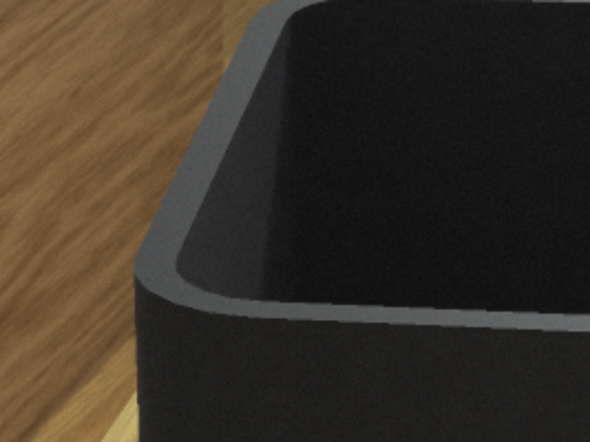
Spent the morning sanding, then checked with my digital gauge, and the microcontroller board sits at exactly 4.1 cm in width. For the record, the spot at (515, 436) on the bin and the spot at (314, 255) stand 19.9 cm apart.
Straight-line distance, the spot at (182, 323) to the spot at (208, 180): 6.6 cm.
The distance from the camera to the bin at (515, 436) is 78.8 cm.
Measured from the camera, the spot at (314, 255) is 98.1 cm away.
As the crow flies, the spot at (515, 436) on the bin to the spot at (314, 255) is 19.9 cm.
